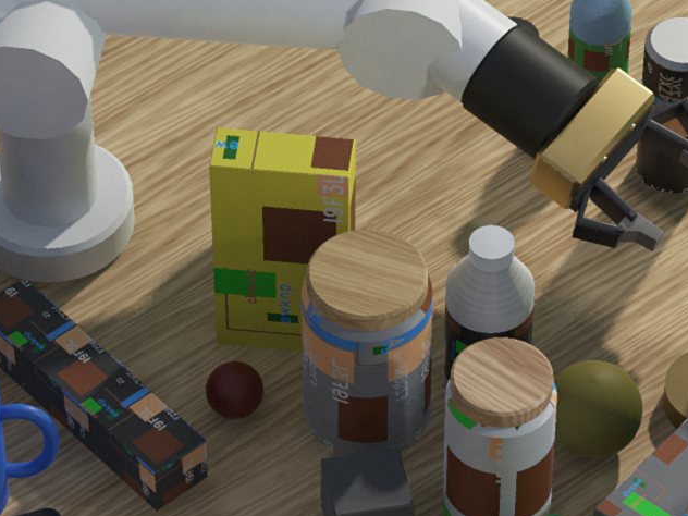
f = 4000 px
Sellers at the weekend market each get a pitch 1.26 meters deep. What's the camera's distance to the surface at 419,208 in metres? 2.87 meters
